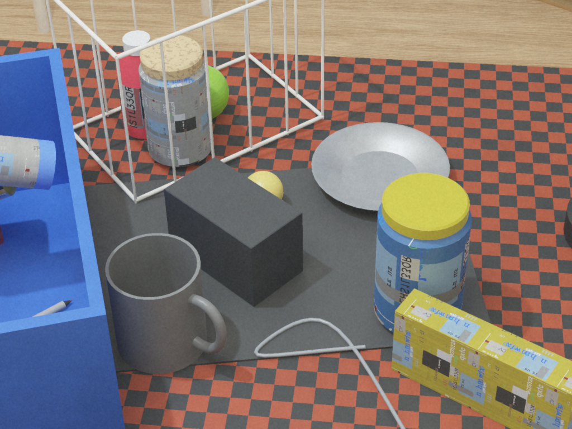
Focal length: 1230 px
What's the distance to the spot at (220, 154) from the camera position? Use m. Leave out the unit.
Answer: 1.381
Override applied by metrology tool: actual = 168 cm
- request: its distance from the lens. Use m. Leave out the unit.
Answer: 1.68
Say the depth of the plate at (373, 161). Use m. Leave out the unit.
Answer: 1.651
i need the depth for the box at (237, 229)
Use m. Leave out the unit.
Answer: 1.419
